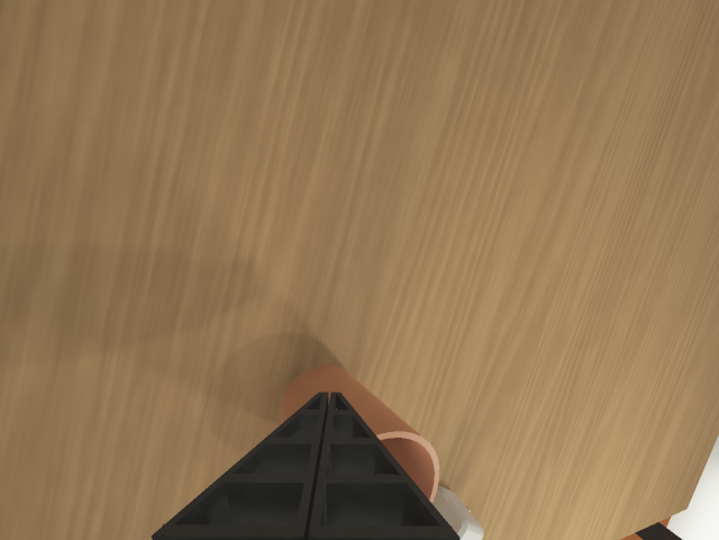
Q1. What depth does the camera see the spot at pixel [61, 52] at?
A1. Estimated at 11.7 centimeters.

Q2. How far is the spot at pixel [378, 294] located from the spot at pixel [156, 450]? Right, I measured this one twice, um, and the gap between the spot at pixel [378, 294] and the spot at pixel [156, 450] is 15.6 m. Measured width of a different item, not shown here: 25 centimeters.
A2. It looks closer to 15.6 centimeters, so I'd double-check that 15.6 m.

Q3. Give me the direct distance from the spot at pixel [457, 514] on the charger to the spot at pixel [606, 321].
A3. Roughly 26.7 centimeters.

